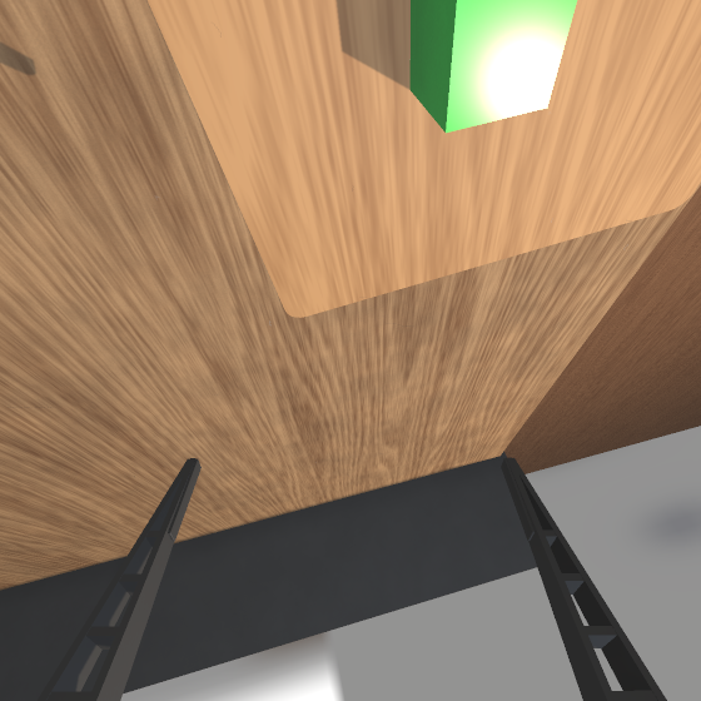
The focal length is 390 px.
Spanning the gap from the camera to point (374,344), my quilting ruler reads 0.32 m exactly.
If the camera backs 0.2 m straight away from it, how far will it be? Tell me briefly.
Going by the figure you gave, it's 0.52 m.
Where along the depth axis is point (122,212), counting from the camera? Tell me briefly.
The depth is 0.184 m.
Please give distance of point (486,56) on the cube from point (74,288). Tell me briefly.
I get 0.22 m.
